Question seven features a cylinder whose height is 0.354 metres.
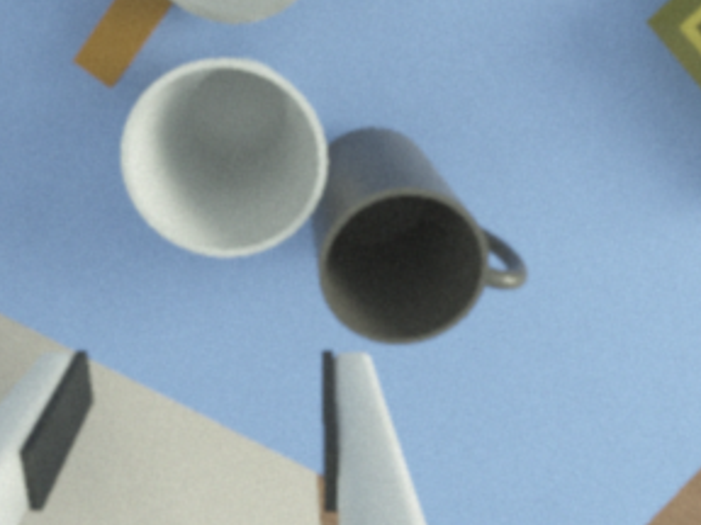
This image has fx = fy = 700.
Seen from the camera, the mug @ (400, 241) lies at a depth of 0.414 metres.
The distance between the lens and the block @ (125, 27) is 0.345 metres.
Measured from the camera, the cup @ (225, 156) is 0.389 metres away.
